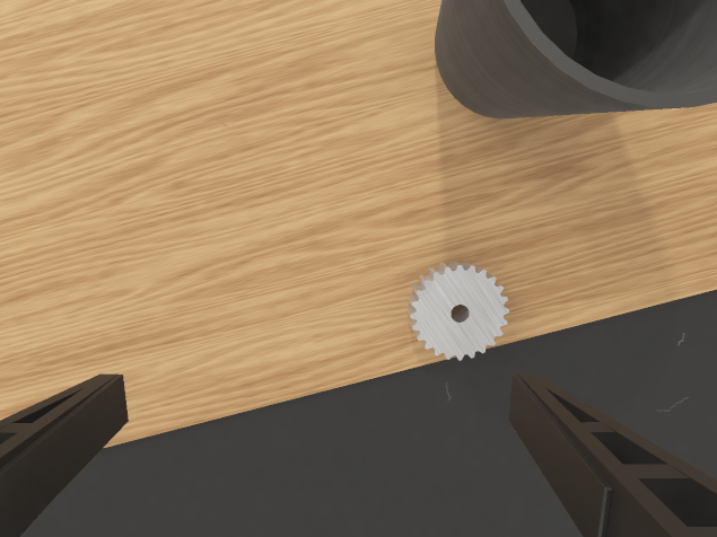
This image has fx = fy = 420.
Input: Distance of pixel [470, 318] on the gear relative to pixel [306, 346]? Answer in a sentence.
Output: The 3D distance between pixel [470, 318] on the gear and pixel [306, 346] comes to 0.08 meters.
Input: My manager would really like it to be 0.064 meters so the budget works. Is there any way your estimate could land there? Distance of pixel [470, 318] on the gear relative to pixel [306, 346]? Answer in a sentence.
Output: Between pixel [470, 318] on the gear and pixel [306, 346], the distance is 0.08 meters.
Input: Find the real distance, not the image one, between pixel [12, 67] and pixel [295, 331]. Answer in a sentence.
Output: The straight-line distance between pixel [12, 67] and pixel [295, 331] is 0.168 meters.
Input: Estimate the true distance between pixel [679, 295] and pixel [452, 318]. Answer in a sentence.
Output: The vector from pixel [679, 295] to pixel [452, 318] has a length of 0.116 meters.
